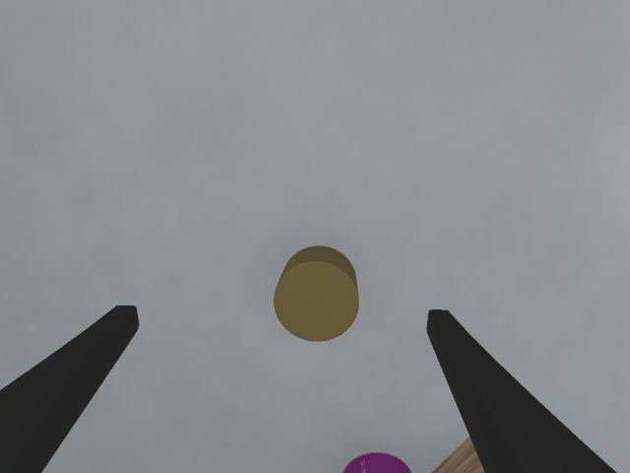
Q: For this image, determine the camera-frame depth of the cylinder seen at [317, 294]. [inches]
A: 8.9 inches
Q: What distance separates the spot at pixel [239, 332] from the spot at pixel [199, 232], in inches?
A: 2.9 inches
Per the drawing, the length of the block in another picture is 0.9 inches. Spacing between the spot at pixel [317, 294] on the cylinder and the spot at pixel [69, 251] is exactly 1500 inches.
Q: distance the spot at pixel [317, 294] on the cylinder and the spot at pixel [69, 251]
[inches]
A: I think there's been a mix-up: it looks like 6.9 inches, not 1500 inches.
